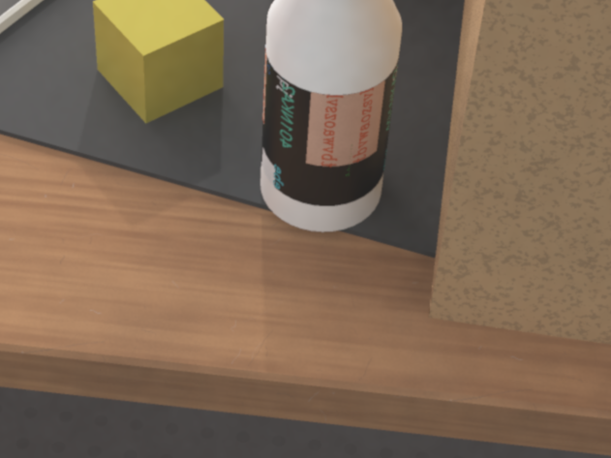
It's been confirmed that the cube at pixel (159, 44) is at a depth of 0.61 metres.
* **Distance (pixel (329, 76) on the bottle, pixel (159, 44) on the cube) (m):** 0.101
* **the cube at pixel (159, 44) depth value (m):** 0.61
